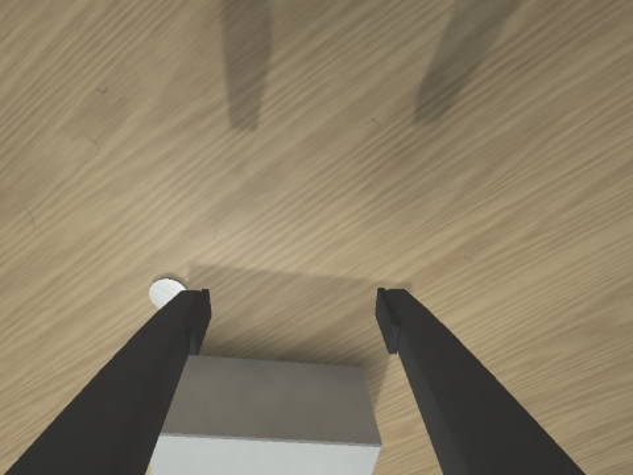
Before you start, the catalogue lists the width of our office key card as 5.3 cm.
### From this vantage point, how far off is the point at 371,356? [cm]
19.4

